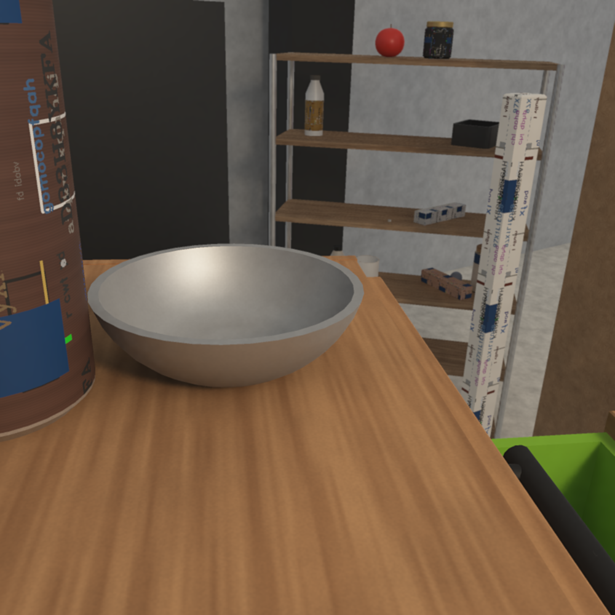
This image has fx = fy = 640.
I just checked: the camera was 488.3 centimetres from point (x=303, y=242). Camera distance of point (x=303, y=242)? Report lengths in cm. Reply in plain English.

The distance from the camera to point (x=303, y=242) is 488.3 centimetres.

